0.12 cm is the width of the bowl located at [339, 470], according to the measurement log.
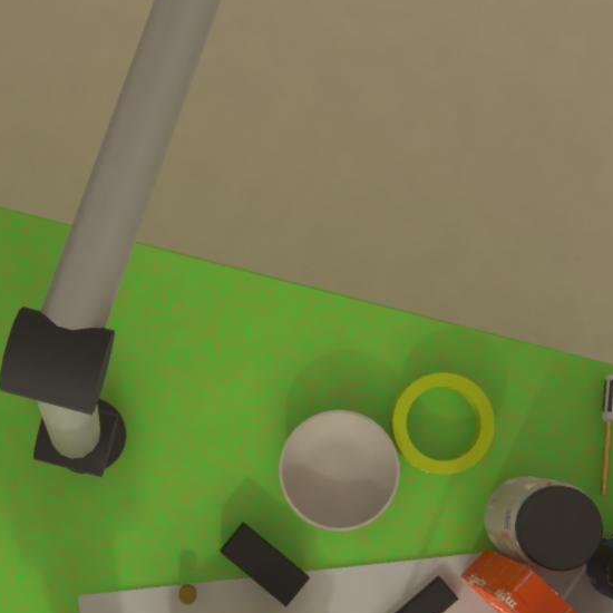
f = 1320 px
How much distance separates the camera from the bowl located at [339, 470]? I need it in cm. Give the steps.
0.12 cm can't be right, so I'll go by the picture.
Real span ≈ 12.1 cm
Edges: (285, 443), (393, 497)
Span in pixels = sqrt((393 - 285)^2 + (497 - 443)^2) = 121 px
Depth = focal length * real span / span in pixels = 1320 * 12.1 / 121 = 132.0 cm
